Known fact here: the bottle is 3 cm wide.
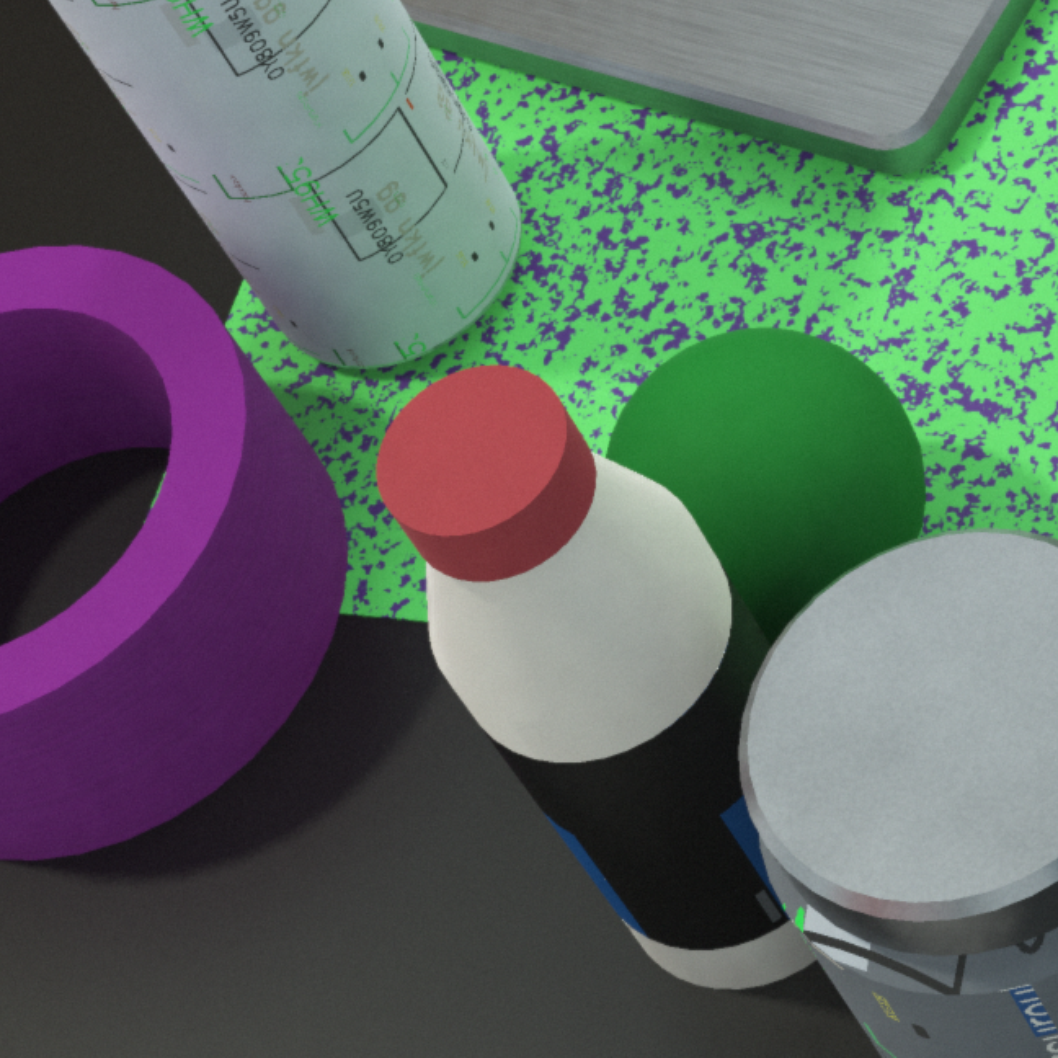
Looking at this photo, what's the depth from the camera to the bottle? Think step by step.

Physical size ≈ 3.0 cm (your figure)
Edges: (501, 754), (738, 595)
Size in the image = √((738 - 501)² + (754 - 595)²) = 285 px
Focal length ≈ 4130 px
Depth = focal length × physical size / size in the image = 4130 × 3.0 / 285 = 43.5 cm
